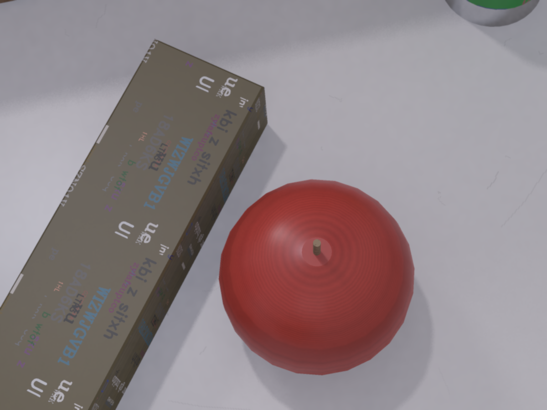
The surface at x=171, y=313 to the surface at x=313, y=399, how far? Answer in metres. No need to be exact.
0.06 metres

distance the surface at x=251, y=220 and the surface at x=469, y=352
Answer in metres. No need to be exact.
0.1 metres

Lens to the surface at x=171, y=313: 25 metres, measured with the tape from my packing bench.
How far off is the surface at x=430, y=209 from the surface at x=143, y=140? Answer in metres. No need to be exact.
0.11 metres

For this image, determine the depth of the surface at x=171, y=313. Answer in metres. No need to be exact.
25 metres can't be right. It looks like about 0.45 metres.

